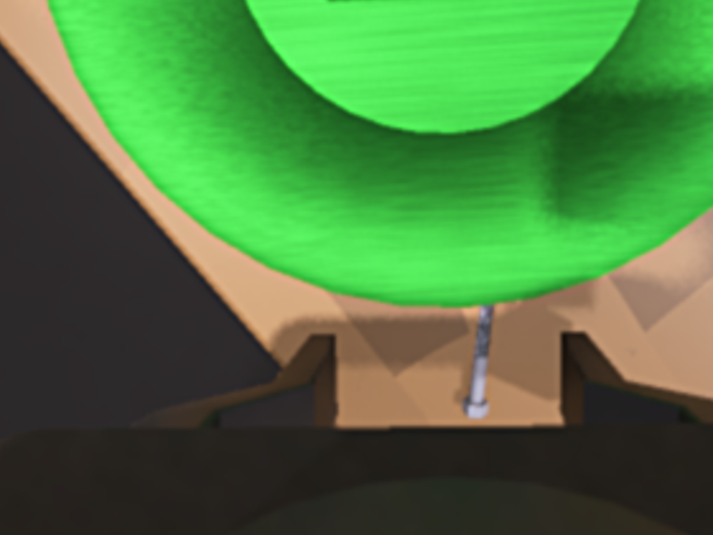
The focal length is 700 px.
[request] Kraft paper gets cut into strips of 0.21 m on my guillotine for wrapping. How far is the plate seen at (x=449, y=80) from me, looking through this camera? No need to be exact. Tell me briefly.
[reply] About 0.13 m from the camera.
